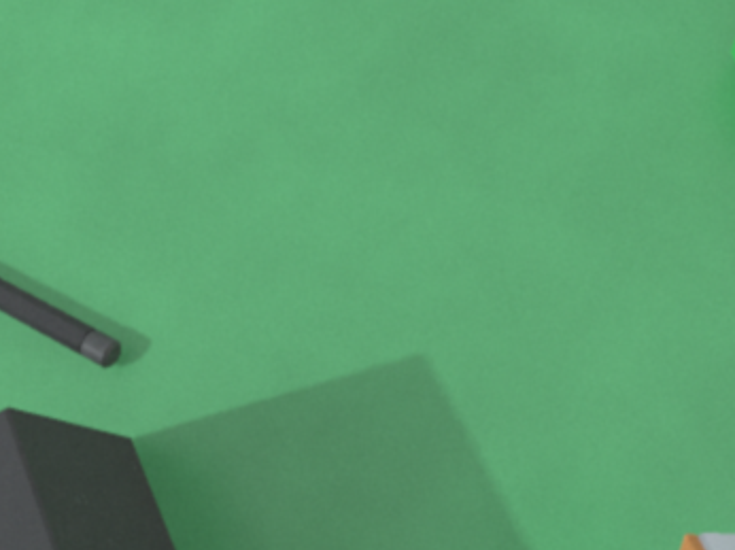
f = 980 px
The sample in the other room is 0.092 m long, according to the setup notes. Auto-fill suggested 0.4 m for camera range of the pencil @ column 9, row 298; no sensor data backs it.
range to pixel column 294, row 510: 0.25 m
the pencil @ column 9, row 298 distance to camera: 0.27 m
